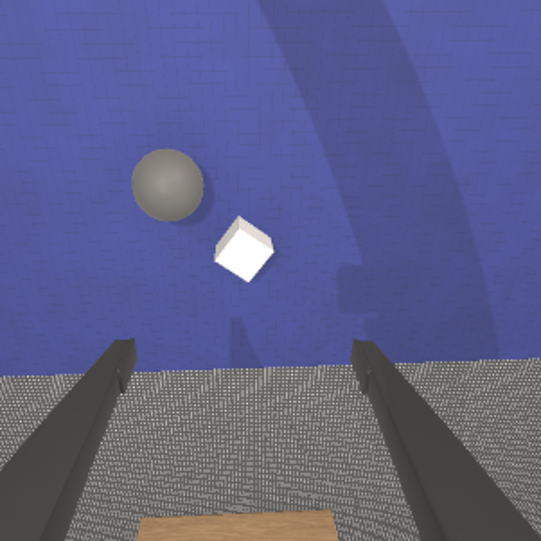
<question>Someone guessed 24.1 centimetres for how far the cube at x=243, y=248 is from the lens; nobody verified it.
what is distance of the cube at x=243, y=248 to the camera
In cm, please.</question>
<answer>The cube at x=243, y=248 sits about 34.7 centimetres away.</answer>
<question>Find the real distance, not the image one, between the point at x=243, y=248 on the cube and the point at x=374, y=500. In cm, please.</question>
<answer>roughly 166.5 centimetres</answer>
